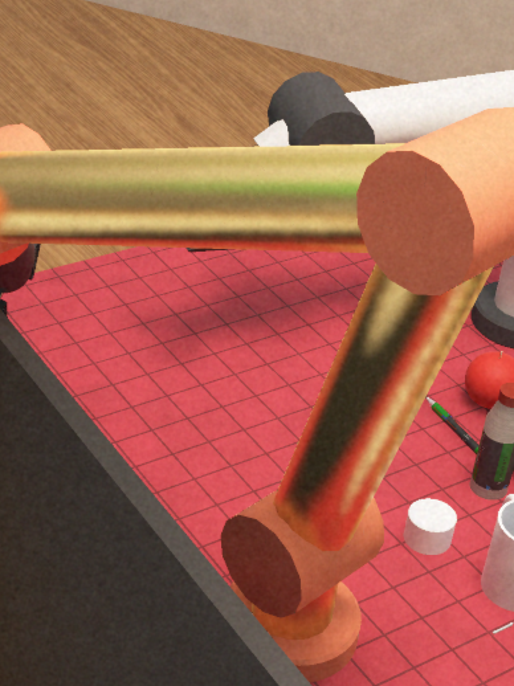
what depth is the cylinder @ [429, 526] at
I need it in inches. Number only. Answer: 57.6
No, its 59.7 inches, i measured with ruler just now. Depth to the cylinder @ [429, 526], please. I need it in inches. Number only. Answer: 59.7
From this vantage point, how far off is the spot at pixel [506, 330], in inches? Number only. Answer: 73.7
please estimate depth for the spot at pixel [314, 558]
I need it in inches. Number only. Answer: 50.1
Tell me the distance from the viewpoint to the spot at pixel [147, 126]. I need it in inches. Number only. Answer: 149.6
